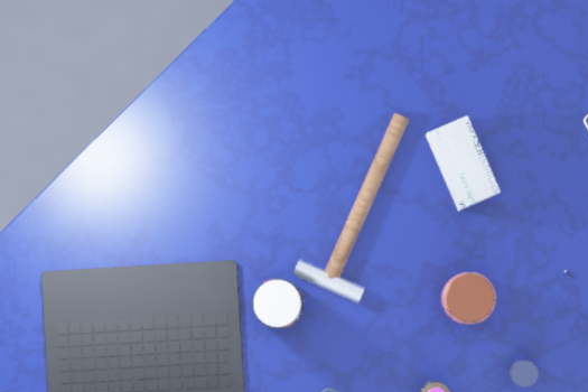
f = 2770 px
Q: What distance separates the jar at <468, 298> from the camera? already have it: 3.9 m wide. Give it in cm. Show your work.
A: 3.9 m can't be right, so I'll go by the picture.
Physical size ≈ 8.1 cm
Edges: (441, 298), (495, 298)
Size in pixels = 495 - 441 = 54 px
Distance from the camera = focal length × physical size / size in pixels = 2770 × 8.1 / 54 = 415.5 cm
